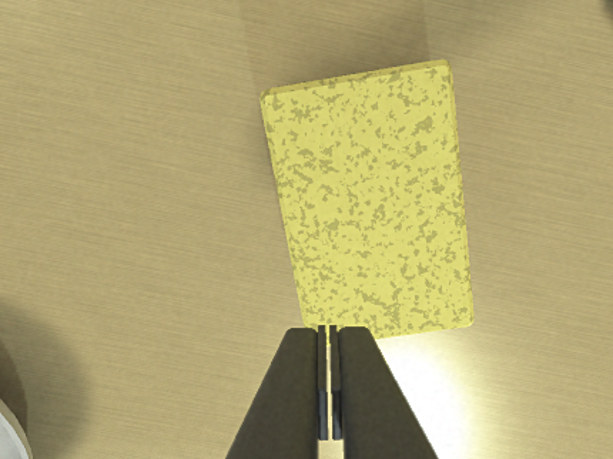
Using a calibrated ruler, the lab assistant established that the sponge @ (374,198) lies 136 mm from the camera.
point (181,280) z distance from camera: 180 mm
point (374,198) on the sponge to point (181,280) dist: 86 mm
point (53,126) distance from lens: 162 mm
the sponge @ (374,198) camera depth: 136 mm
